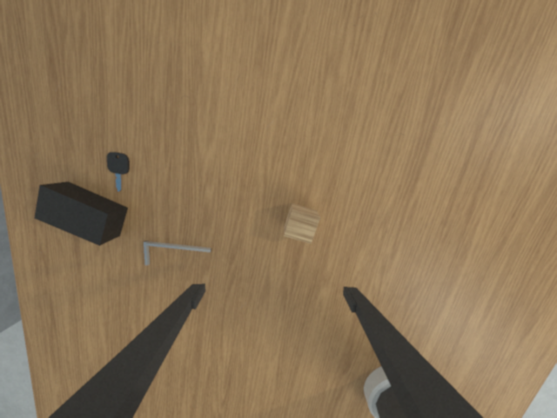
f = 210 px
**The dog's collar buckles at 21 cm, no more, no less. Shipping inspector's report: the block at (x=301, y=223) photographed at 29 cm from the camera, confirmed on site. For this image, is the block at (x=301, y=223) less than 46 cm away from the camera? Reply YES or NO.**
YES.

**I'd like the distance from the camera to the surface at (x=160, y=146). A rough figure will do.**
Around 31 cm.

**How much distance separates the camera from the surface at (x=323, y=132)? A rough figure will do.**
Around 30 cm.

